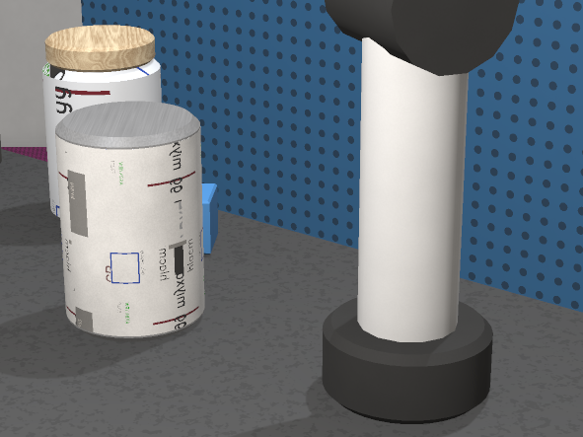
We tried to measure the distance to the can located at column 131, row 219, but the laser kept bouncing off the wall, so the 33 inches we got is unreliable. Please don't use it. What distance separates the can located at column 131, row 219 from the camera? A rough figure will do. 27 inches
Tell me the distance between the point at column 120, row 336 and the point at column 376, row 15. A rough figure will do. 9 inches
